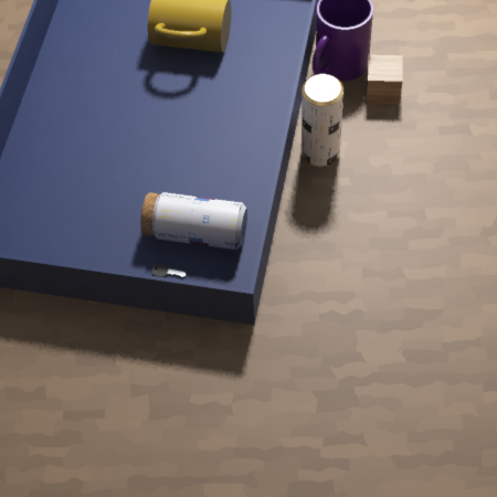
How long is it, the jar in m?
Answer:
0.13 metres
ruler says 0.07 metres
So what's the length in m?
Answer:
0.07 metres
